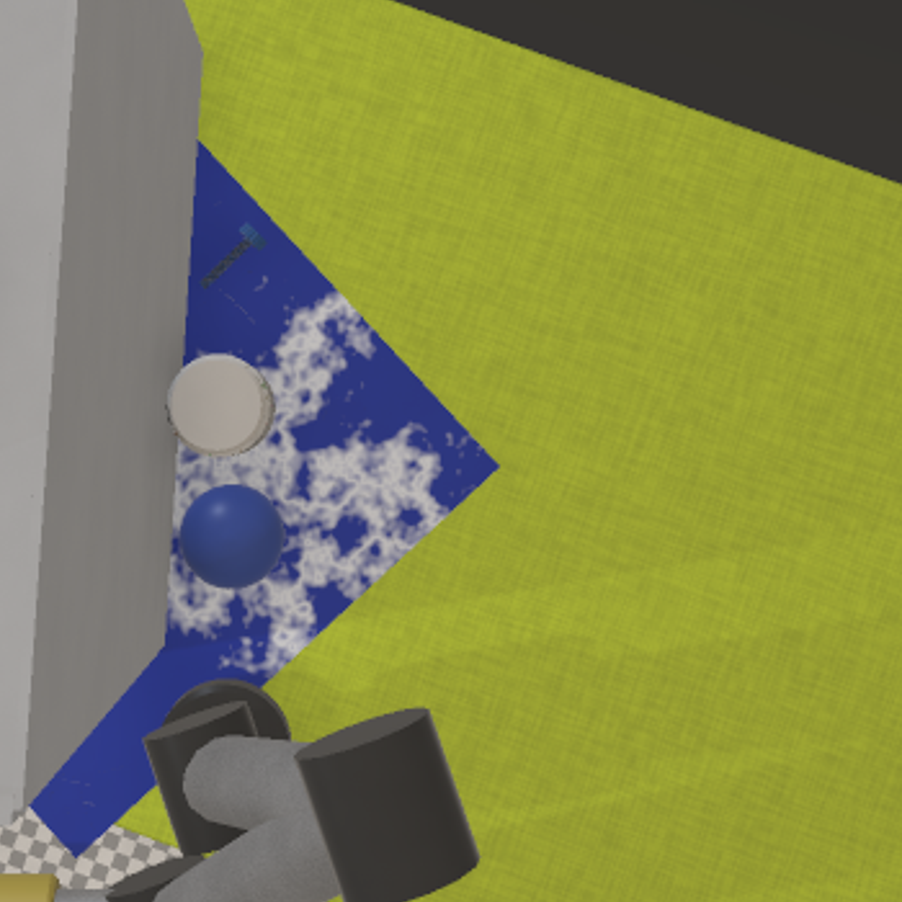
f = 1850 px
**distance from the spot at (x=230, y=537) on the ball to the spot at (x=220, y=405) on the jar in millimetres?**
92 millimetres

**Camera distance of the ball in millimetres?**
1140 millimetres

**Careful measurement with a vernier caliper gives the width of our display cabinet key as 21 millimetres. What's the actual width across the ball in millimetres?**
63 millimetres

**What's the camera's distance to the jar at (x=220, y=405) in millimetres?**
1099 millimetres

